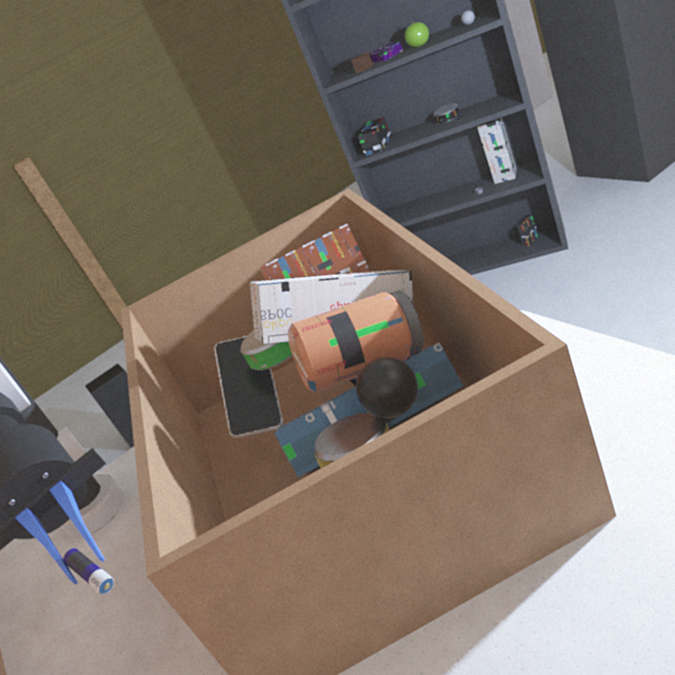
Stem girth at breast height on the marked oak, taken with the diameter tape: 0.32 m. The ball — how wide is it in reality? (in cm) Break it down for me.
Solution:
Depth ≈ 76.0 cm
Endpoints: (365, 365), (408, 409)
Size in pixels = √((408 - 365)² + (409 - 365)²) = 62 px
Focal length ≈ 720 px
Physical size = depth × size in pixels / focal length = 76.0 × 62 / 720 = 6.5 cm
